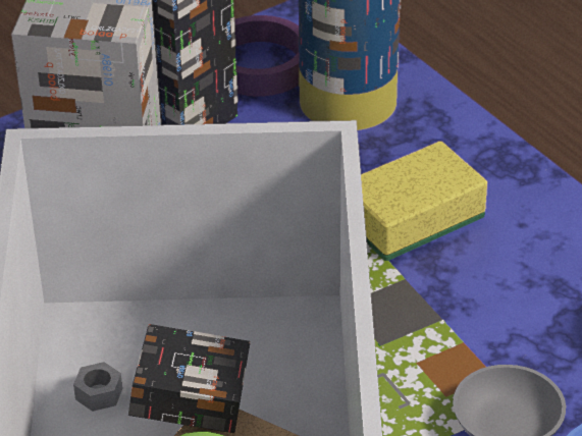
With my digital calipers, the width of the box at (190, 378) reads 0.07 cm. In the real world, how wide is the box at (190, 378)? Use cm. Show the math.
0.07 cm can't be right, so I'll go by the picture.
Depth ~ 130.8 cm
Opposite edges: (137, 369), (241, 387)
Size in pixels = sqrt((241 - 137)**2 + (387 - 369)**2) = 106 px
Focal length ~ 1870 px
Actual size = depth * size in pixels / focal length = 130.8 * 106 / 1870 = 7.4 cm
